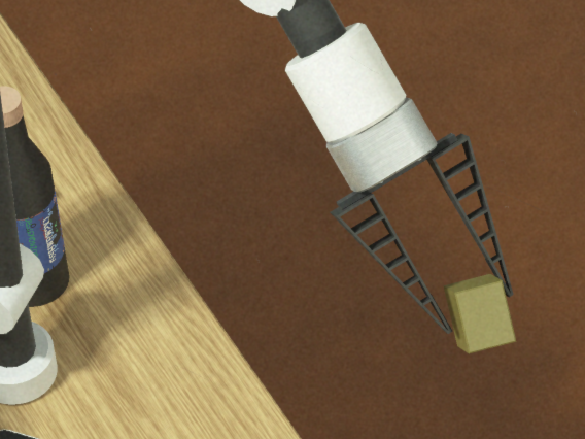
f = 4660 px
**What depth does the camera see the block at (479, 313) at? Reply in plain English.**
Depth: 3.53m.

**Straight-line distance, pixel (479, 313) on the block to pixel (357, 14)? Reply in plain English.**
The distance is about 1.67m.

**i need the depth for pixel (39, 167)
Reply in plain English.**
It's 3.84m away.

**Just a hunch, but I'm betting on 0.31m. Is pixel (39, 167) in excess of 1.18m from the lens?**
Yes.

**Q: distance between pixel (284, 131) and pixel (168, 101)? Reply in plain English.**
Close to 0.14m.

